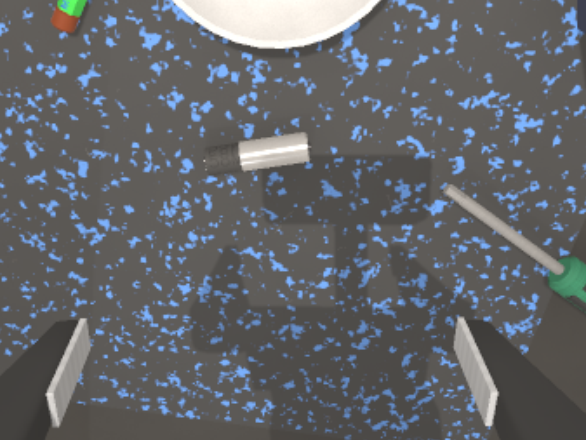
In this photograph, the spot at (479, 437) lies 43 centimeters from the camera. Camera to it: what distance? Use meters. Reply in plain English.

The answer is 0.43 metres.

